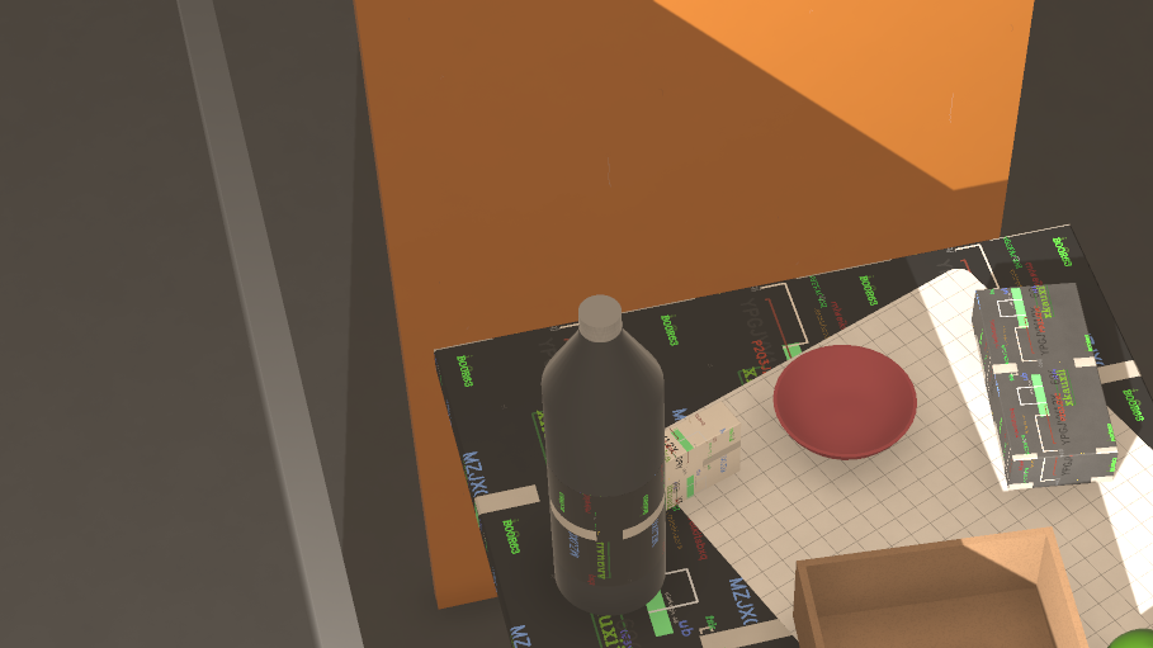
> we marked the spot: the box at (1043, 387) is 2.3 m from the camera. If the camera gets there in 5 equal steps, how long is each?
0.46 m
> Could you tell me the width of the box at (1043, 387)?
around 0.1 m
